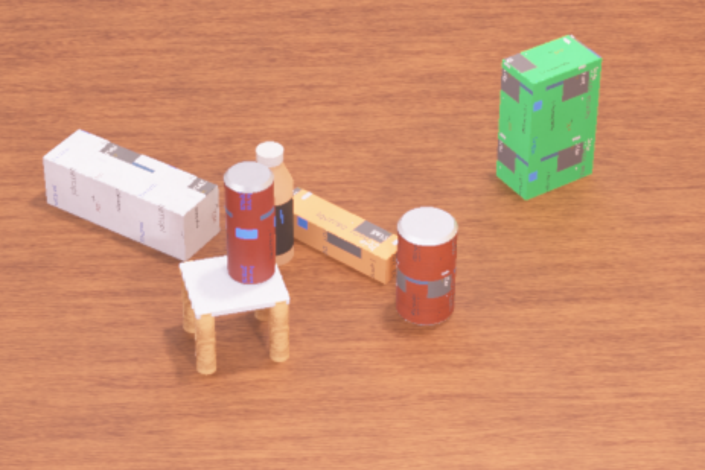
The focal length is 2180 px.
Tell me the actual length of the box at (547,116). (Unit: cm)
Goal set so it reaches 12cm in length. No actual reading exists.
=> 19
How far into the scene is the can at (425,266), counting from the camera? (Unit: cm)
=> 238
